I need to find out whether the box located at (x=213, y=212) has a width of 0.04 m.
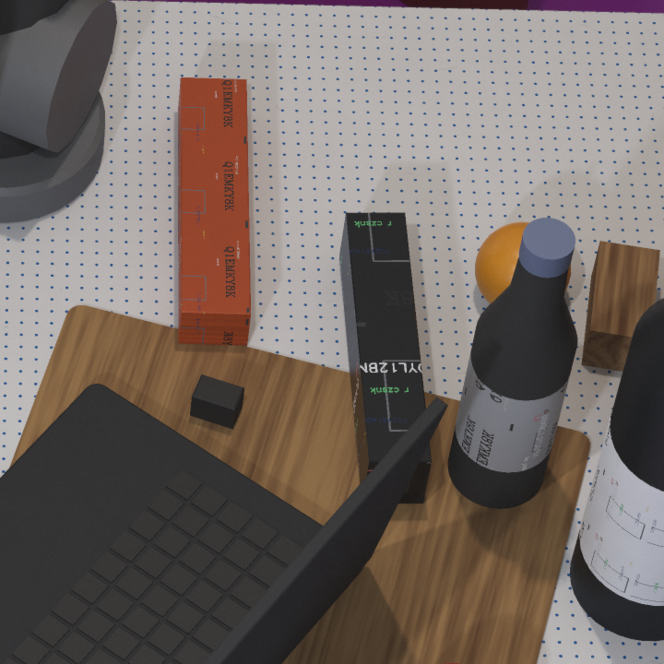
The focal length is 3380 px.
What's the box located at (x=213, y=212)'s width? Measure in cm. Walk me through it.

Depth ≈ 216.3 cm
Edge pixels: (178, 211), (248, 211)
Size in pixels = 248 − 178 = 70 px
Physical size = depth × size in pixels ÷ focal length = 216.3 × 70 ÷ 3380 = 4.5 cm
